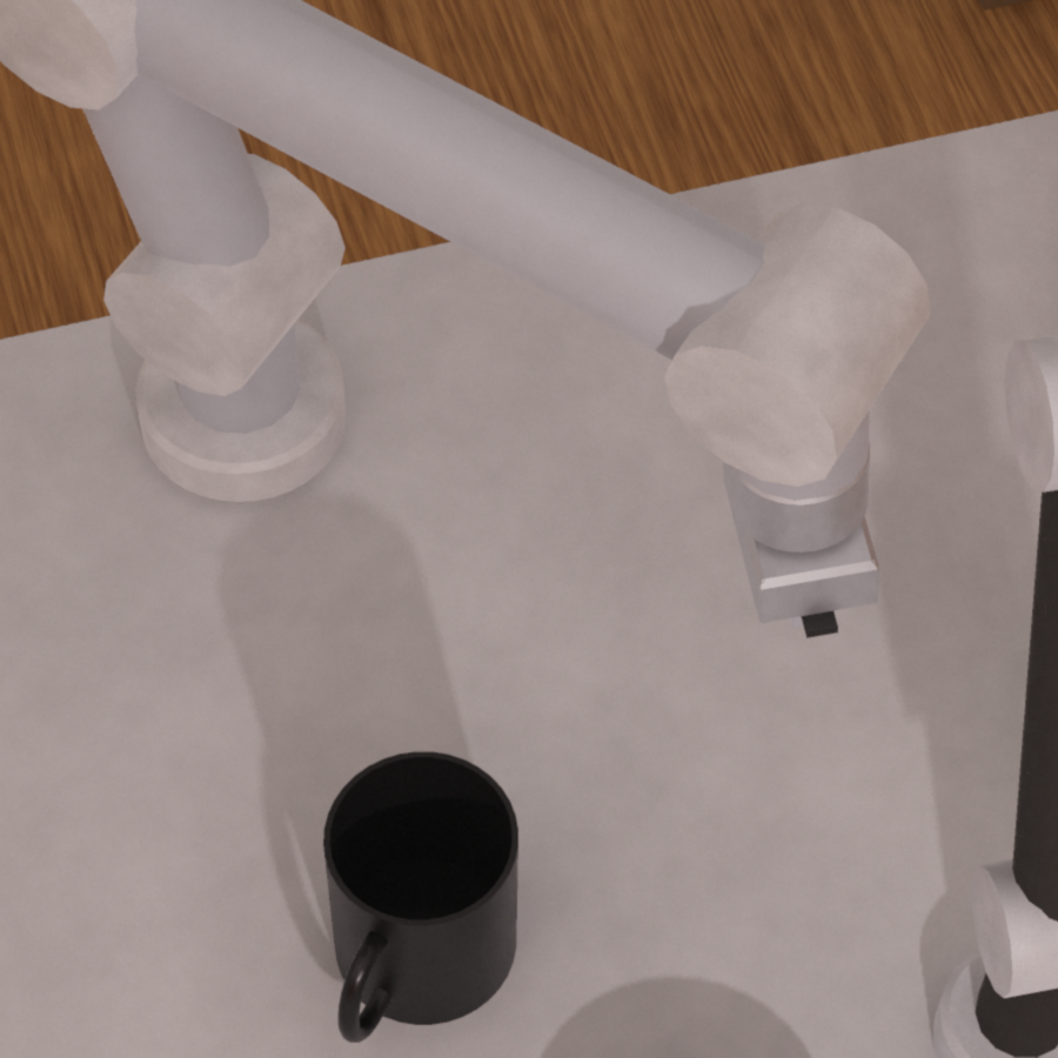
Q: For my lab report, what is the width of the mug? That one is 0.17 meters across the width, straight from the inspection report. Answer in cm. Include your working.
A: True span: about 17.0 cm (given)
Answer: 17.0 cm
